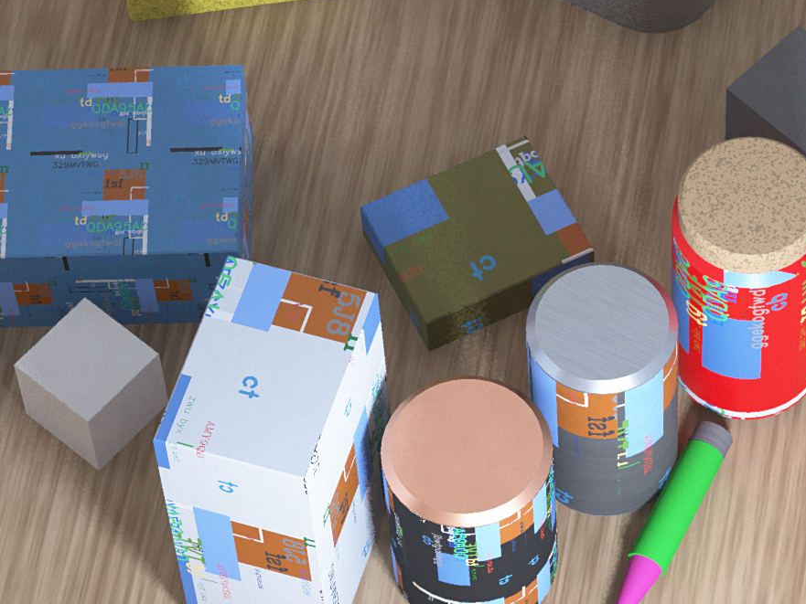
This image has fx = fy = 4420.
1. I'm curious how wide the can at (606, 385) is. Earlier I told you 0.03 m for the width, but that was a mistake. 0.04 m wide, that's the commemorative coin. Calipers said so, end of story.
about 0.06 m
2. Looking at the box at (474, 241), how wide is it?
about 0.09 m
